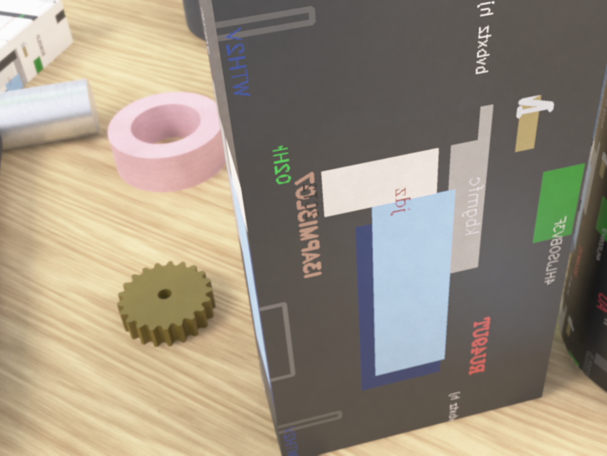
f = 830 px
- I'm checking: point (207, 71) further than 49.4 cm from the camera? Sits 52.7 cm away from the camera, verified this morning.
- yep
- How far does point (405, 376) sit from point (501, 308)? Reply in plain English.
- Straight line: 4.2 cm.
